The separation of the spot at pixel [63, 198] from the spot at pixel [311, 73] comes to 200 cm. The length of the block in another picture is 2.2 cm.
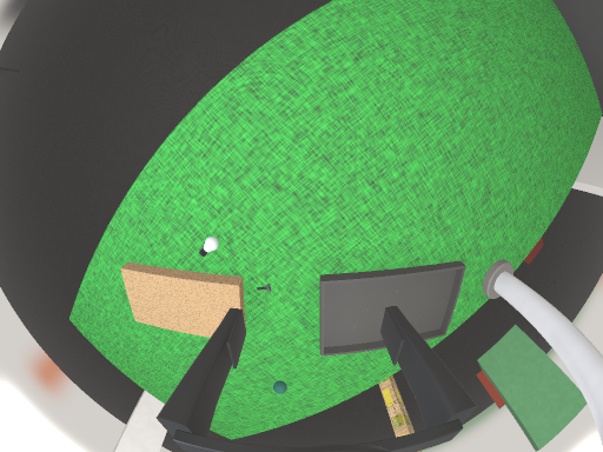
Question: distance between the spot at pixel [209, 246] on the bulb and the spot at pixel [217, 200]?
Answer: 6.9 cm

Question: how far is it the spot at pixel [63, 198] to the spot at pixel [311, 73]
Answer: 200 cm

